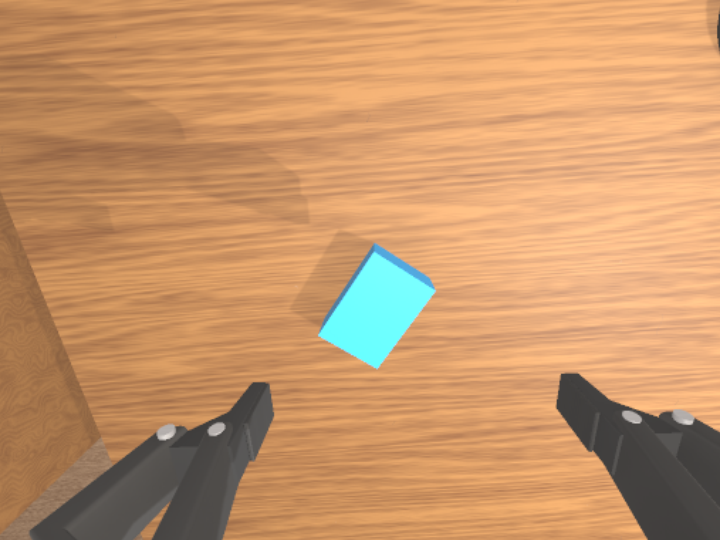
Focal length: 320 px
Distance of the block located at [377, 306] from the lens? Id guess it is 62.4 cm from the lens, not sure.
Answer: 22.1 cm
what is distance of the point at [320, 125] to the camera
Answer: 21.4 cm
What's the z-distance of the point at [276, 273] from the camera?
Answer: 24.8 cm
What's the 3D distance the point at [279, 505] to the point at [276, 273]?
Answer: 23.8 cm
